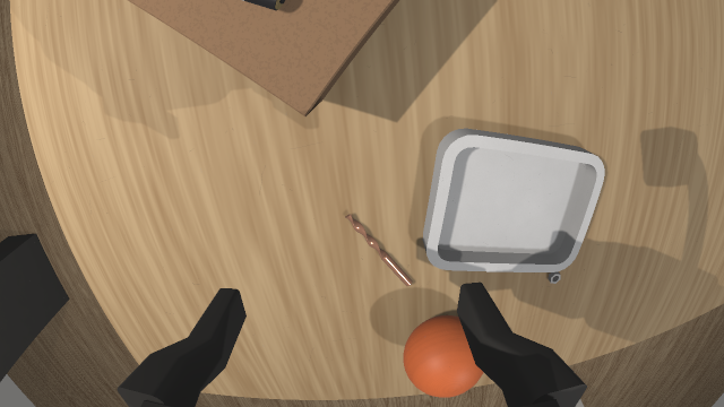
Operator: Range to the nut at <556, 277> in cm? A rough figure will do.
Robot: Looks like 25 centimeters.
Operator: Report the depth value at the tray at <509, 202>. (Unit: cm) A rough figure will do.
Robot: Roughly 22 centimeters.
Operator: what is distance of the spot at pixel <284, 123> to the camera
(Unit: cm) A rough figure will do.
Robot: The spot at pixel <284, 123> sits about 20 centimeters away.
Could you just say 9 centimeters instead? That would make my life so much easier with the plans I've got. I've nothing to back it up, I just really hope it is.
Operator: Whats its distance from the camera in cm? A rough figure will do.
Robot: Its depth is about 20 centimeters.
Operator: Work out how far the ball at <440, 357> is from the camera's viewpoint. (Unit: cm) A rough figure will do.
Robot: Looks like 21 centimeters.
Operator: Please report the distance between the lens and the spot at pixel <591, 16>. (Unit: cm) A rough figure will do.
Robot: That's 16 centimeters.
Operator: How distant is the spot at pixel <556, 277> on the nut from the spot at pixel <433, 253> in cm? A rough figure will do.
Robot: My estimate is 12 centimeters.
